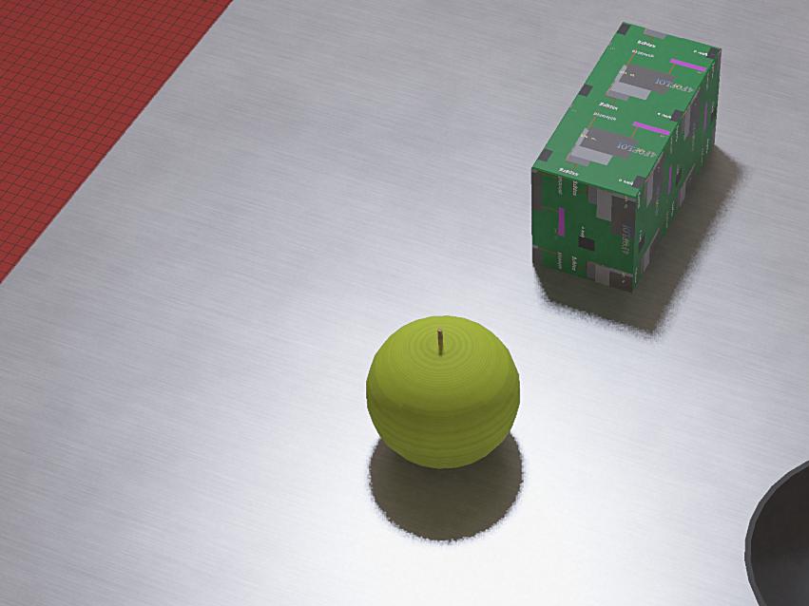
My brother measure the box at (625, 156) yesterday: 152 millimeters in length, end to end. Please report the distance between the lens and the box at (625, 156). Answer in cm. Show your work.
True size = 15.2 cm, as given
Edge pixels: (560, 270), (687, 39)
Size in pixels = sqrt((687 - 560)**2 + (270 - 39)**2) = 264 px
Focal length ~ 2190 px
Depth = focal length * true size / size in pixels = 2190 * 15.2 / 264 = 126.1 cm
